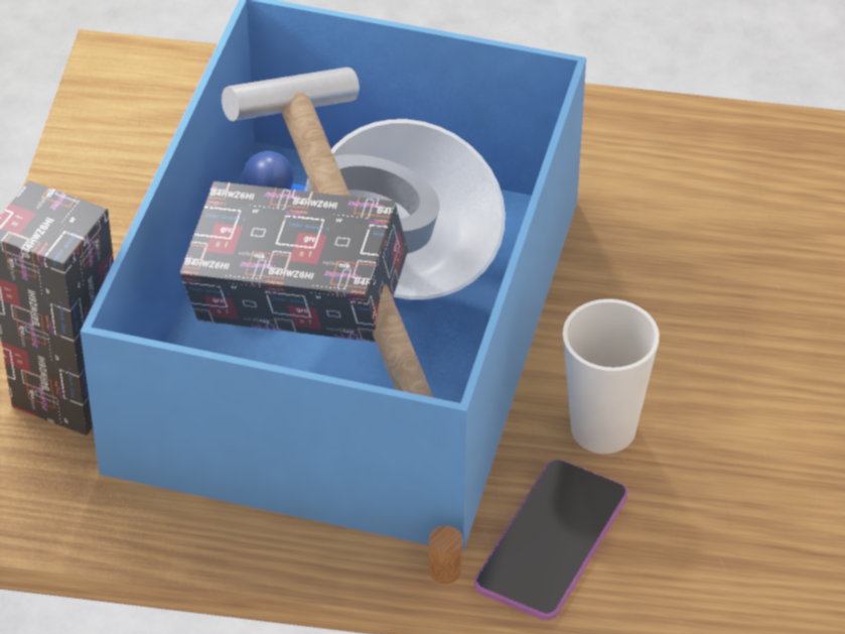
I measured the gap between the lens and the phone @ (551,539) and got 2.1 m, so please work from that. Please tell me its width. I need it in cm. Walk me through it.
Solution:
Depth = 210.0 cm (as stated)
Endpoints: (514, 516), (588, 561)
Apparent span = sqrt((588 - 514)^2 + (561 - 516)^2) = 87 px
Focal length: about 2740 px
Actual span = depth * apparent span / focal length = 210.0 * 87 / 2740 = 6.7 cm
